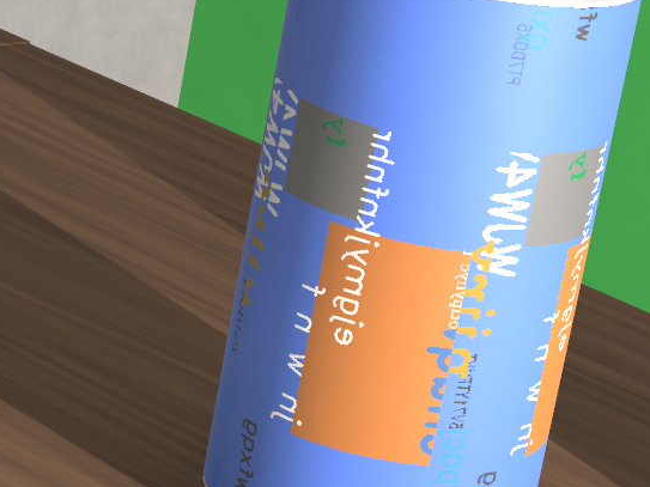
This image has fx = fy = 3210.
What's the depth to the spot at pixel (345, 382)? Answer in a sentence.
The distance from the camera to the spot at pixel (345, 382) is 0.603 meters.
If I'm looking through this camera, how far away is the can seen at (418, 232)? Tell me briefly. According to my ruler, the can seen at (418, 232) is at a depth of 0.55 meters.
The depth of the can seen at (418, 232) is 0.55 meters.
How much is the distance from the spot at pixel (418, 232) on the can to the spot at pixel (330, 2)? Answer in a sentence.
The Euclidean distance from the spot at pixel (418, 232) on the can to the spot at pixel (330, 2) measures 0.042 meters.
